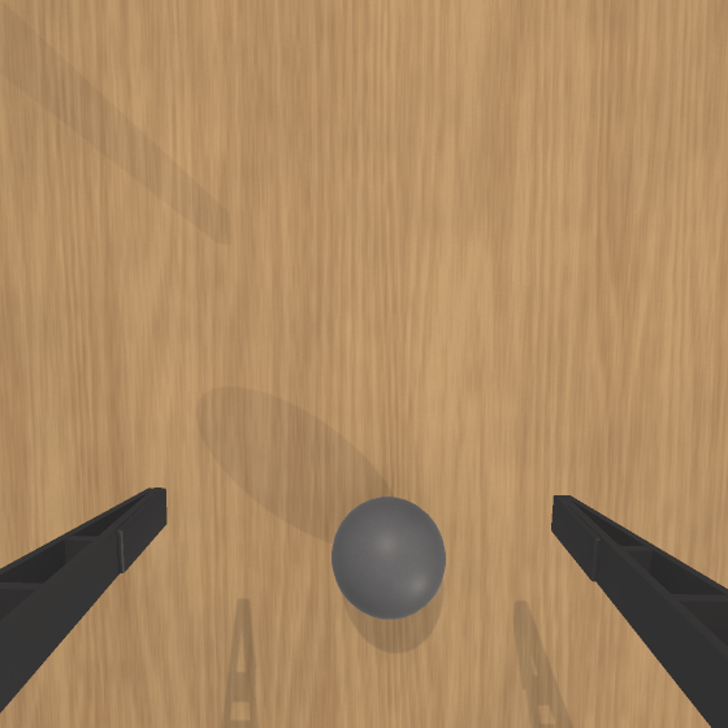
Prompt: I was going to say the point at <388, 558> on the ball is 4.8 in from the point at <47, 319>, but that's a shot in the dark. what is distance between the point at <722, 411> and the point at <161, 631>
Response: 9.7 in.

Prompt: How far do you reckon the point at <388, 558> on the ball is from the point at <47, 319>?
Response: 6.4 in.

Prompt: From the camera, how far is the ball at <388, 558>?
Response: 6.4 in.

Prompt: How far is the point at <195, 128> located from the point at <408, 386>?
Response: 5.2 in.

